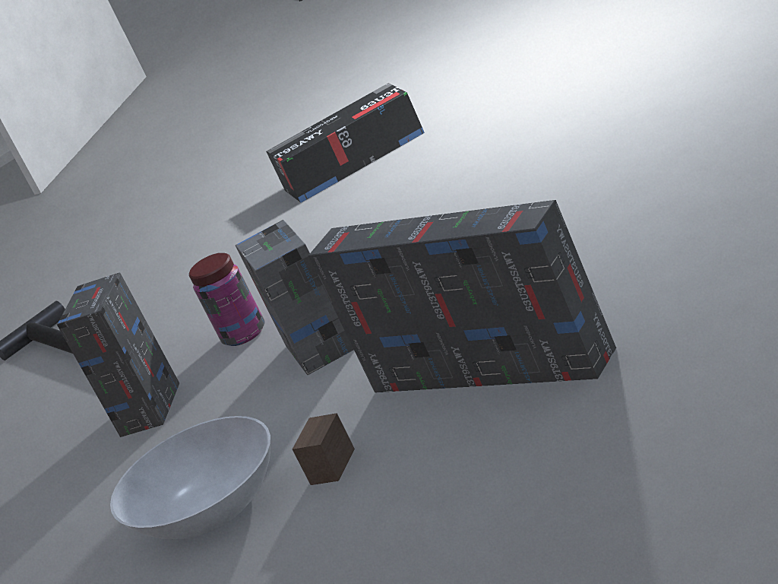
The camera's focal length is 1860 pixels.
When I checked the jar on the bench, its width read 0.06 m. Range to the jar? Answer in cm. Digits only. 229
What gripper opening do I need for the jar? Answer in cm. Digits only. 6
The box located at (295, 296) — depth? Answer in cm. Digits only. 214
